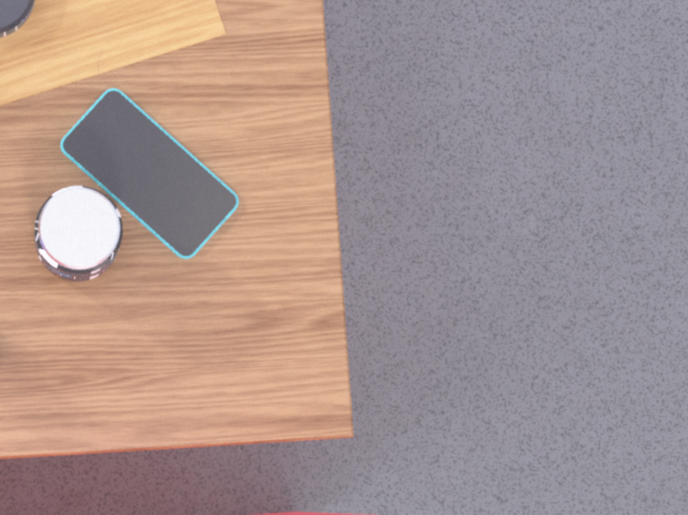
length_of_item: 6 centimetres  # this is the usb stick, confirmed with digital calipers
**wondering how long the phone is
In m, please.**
0.16

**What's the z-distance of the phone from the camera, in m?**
2.88

